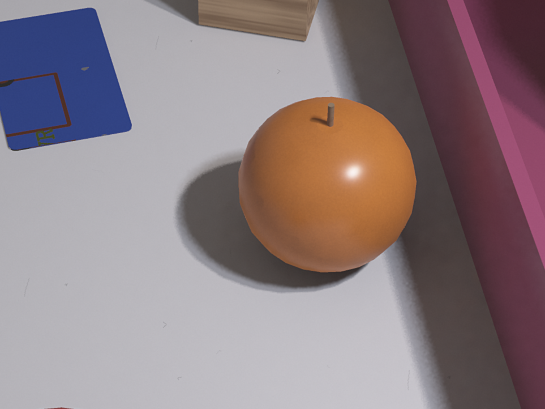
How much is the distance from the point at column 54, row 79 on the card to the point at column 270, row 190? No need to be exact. It comes to 6 in.
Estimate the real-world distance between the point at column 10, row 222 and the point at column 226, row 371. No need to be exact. It comes to 5 in.
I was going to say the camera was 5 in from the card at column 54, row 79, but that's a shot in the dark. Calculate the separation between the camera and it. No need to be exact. 30 in from the camera.
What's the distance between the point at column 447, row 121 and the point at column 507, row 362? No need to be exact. approx 4 in
